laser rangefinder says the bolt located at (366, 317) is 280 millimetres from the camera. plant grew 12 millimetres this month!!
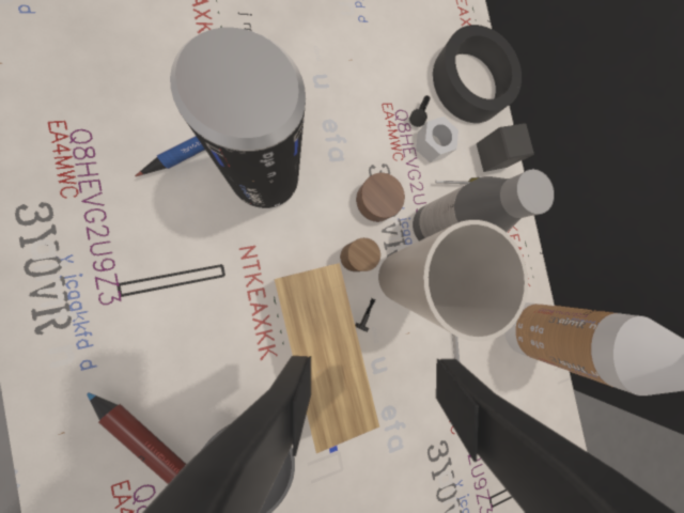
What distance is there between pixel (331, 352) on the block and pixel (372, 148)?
249 millimetres

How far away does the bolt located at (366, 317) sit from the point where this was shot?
280 millimetres

